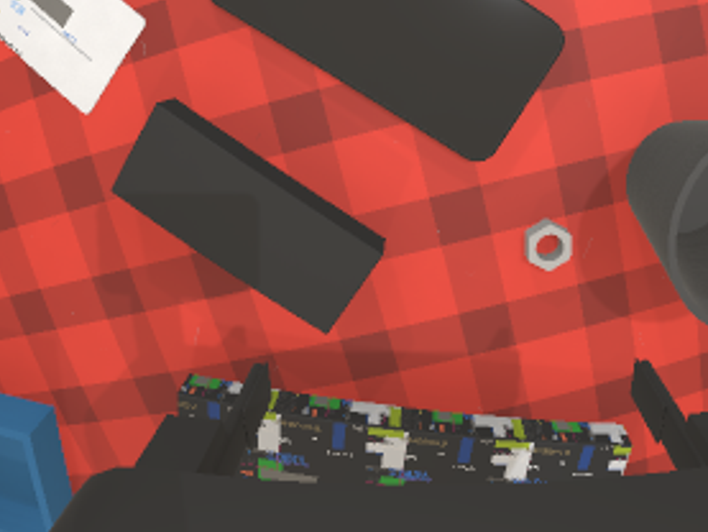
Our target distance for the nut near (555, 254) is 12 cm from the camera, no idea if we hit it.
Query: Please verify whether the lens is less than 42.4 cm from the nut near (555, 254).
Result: yes
